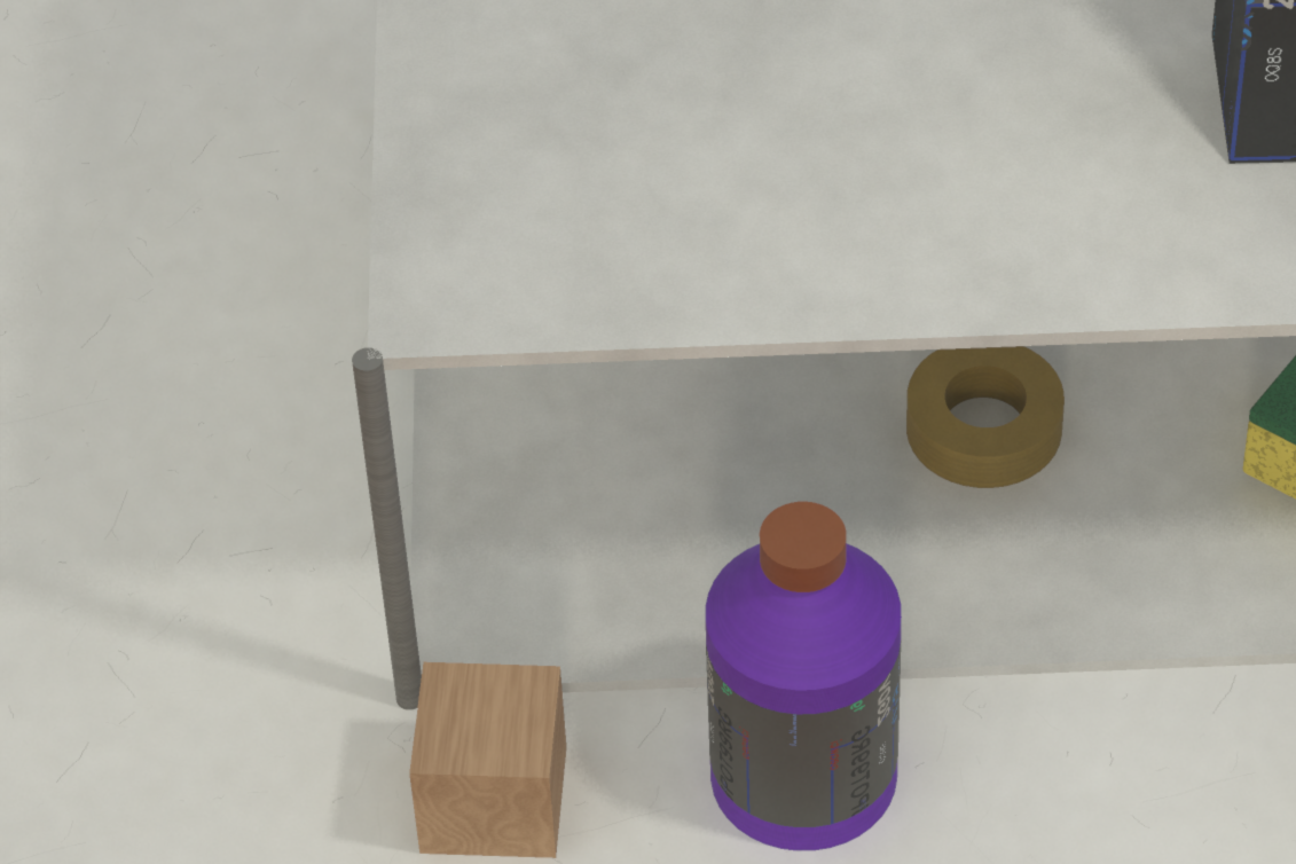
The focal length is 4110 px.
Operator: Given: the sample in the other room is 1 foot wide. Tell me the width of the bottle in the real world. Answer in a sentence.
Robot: Edge to edge, the bottle spans 0.2 feet.
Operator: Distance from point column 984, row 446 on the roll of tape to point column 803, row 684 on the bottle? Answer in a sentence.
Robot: A straight line from point column 803, row 684 on the bottle to point column 984, row 446 on the roll of tape would be 0.7 feet long.
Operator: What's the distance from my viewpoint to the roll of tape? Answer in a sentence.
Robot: Relative to the camera, the roll of tape sits at a depth of 5.2 feet.
